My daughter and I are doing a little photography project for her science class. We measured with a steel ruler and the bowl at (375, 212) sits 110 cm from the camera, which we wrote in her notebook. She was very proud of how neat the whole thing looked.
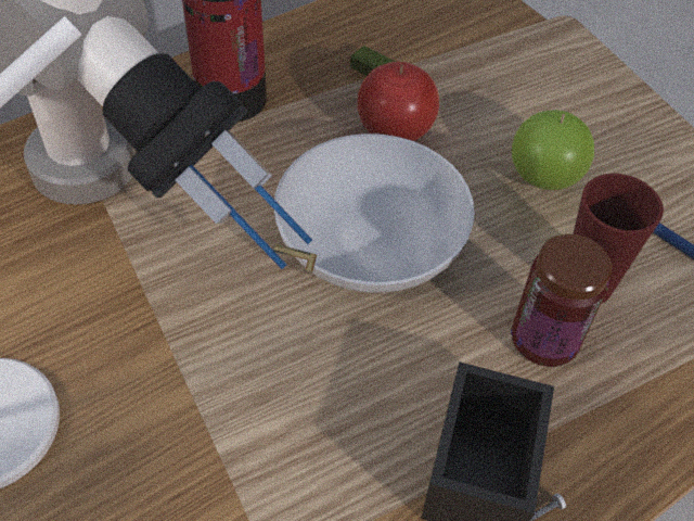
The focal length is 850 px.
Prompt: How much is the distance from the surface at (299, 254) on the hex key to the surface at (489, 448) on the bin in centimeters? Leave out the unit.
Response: 28.8

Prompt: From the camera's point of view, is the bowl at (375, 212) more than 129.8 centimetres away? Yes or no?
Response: no

